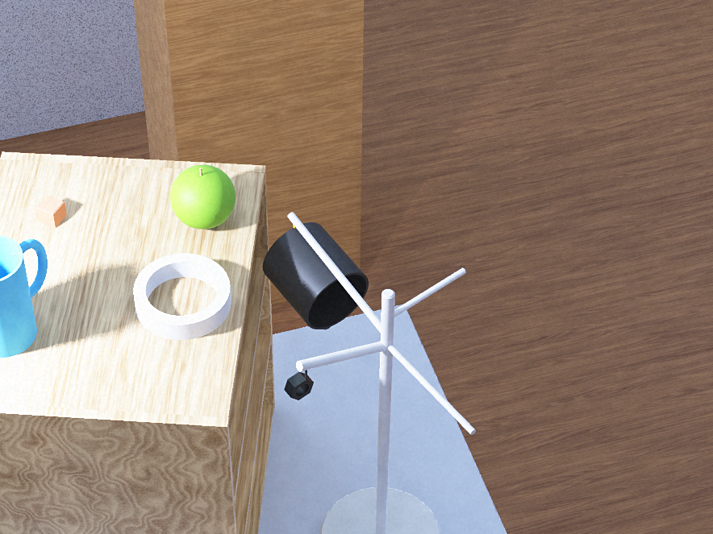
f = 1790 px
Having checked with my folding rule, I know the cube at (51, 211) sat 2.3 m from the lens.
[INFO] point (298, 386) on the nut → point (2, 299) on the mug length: 0.4 m
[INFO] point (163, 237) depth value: 2.3 m
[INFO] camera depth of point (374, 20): 4.9 m
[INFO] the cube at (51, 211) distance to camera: 2.3 m
